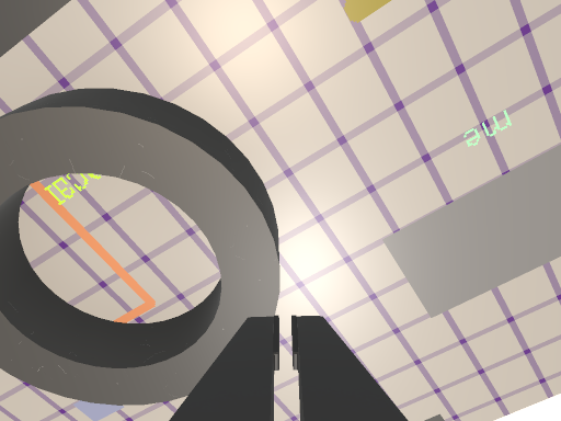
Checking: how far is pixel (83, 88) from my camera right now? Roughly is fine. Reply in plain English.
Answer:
About 14 centimeters from the camera.
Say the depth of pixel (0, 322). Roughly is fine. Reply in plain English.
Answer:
It's roughly 15 centimeters from the lens.
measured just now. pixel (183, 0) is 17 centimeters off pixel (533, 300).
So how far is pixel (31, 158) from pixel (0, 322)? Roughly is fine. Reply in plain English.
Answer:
I get 6 centimeters.
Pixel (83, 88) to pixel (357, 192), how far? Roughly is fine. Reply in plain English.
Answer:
I get 10 centimeters.
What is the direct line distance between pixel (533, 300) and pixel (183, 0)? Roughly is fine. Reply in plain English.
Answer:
17 centimeters
